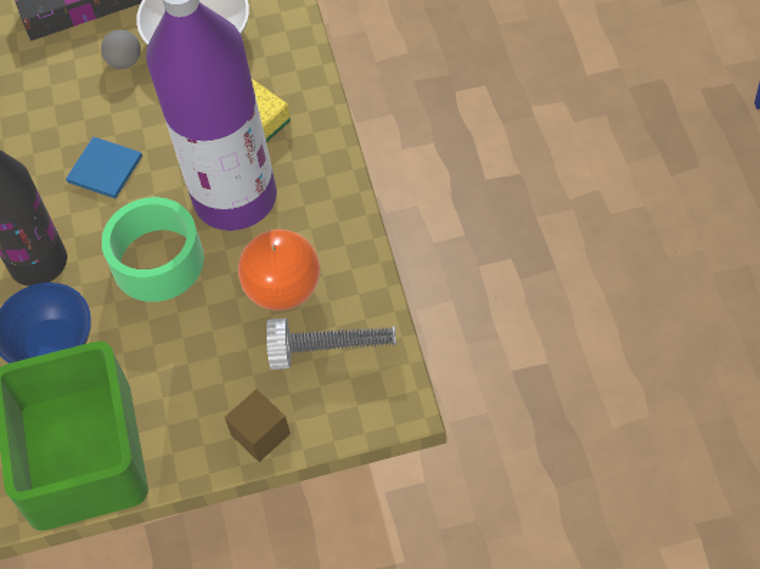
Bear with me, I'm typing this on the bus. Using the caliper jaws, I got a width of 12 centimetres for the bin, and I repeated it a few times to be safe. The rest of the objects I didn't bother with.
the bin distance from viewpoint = 135 centimetres
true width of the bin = 12 centimetres
